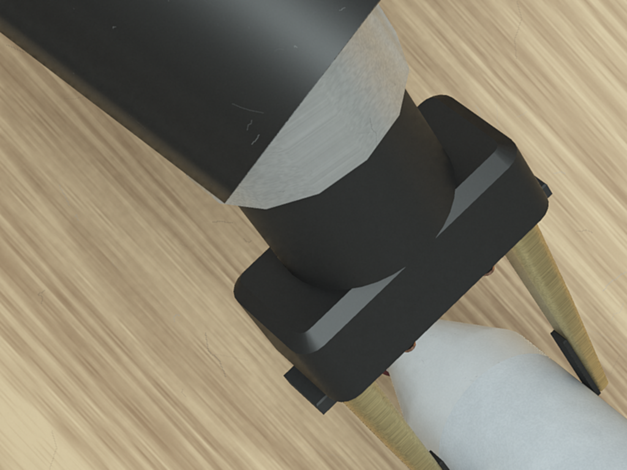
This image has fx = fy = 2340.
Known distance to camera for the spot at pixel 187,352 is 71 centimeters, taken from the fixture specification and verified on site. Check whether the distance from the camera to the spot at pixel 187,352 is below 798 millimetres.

Yes

